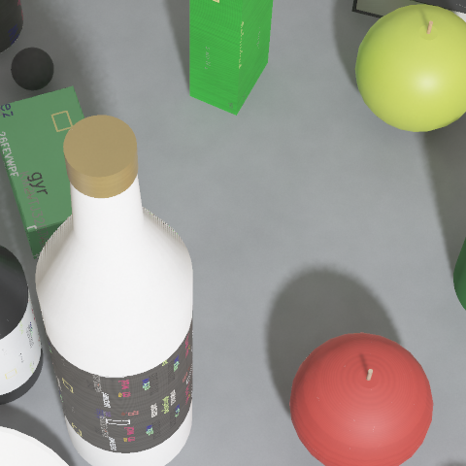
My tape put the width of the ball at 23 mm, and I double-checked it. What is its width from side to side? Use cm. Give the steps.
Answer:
Actual size = 2.3 cm (from the question)
Answer: 2.3 cm
